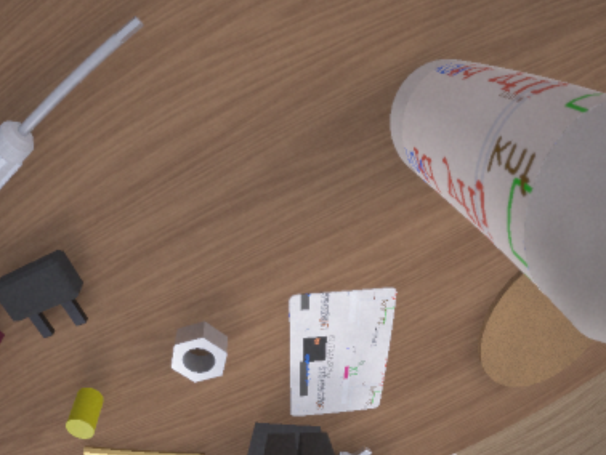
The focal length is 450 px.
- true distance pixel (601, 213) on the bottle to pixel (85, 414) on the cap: 24 cm.
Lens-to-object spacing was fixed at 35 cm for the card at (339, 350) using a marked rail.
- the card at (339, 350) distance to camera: 35 cm.
